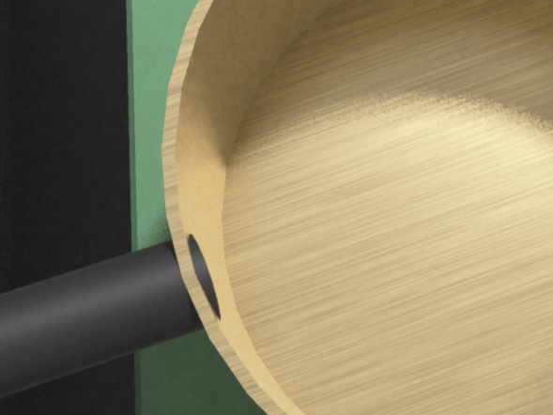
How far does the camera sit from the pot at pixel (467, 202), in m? Depth: 0.394 m.
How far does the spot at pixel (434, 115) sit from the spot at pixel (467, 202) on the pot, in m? Approximately 0.027 m.
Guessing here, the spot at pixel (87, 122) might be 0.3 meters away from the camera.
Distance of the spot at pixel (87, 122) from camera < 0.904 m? No
